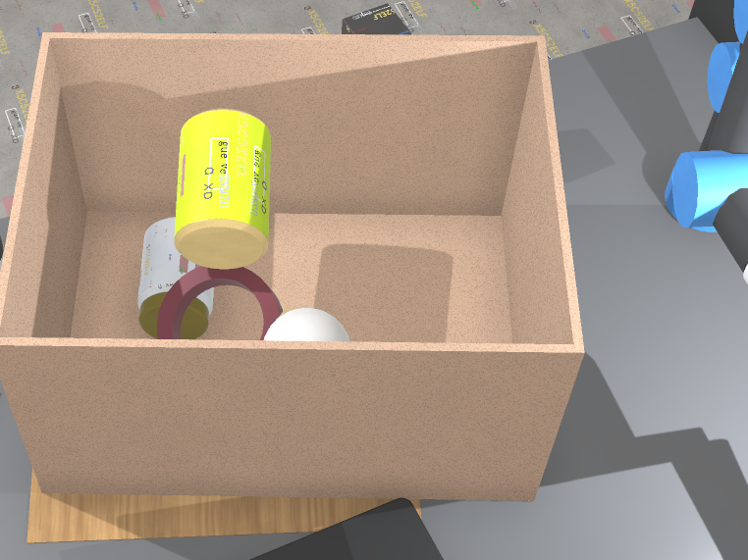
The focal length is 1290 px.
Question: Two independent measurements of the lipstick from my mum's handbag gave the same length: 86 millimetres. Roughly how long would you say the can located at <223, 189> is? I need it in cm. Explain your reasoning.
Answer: Depth ~ 102.5 cm
Edge pixels: (220, 268), (224, 108)
Size in the image = sqrt((224 - 220)**2 + (268 - 108)**2) = 160 px
Physical size = depth * size in the image / focal length = 102.5 * 160 / 1290 = 12.7 cm
